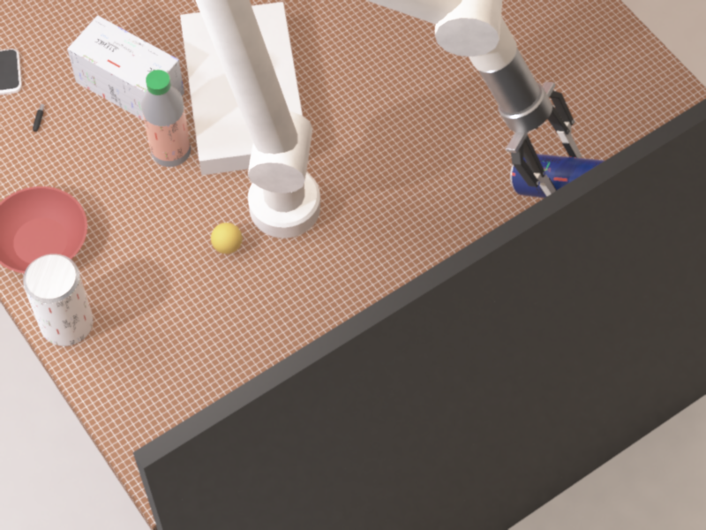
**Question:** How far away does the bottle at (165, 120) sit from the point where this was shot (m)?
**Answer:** The range from the camera to the bottle at (165, 120) is 2.05 meters.

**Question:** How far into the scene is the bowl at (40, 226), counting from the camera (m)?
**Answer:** The bowl at (40, 226) sits 2.09 meters from the camera.

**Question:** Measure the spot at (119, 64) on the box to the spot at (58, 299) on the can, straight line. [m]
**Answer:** The distance from the spot at (119, 64) on the box to the spot at (58, 299) on the can is 0.37 meters.

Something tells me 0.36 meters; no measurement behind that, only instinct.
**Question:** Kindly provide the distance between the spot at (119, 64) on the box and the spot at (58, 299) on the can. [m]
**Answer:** Measured in 3D, the distance from the spot at (119, 64) on the box to the spot at (58, 299) on the can is 0.37 meters.

